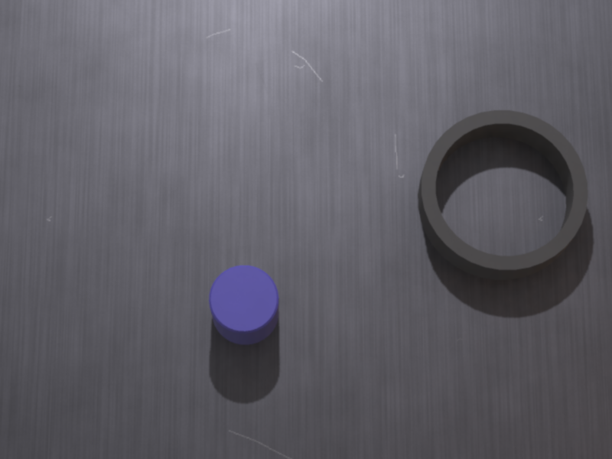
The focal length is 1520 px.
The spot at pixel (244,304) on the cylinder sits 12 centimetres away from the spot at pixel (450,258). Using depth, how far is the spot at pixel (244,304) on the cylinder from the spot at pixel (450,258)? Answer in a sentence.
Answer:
The straight-line distance between the spot at pixel (244,304) on the cylinder and the spot at pixel (450,258) is 12 centimetres.
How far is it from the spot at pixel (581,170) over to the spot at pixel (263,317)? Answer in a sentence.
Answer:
The Euclidean distance from the spot at pixel (581,170) to the spot at pixel (263,317) measures 19.4 centimetres.
